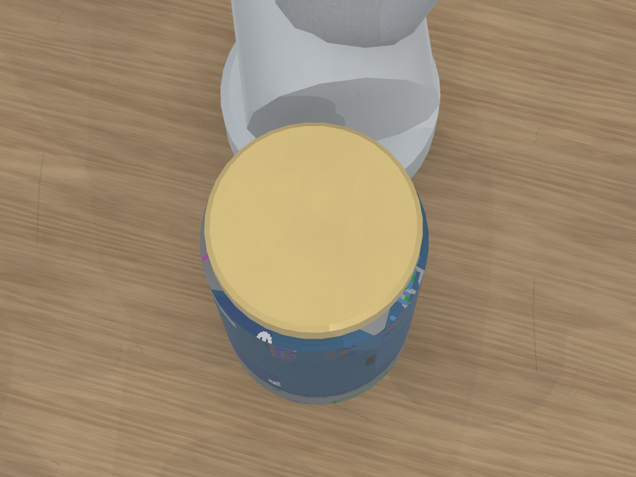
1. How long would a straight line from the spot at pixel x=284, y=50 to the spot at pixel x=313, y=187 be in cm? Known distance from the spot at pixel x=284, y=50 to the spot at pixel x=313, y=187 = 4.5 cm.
4.5 cm
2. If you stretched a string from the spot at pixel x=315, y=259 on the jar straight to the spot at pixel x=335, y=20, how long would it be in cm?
~6.5 cm
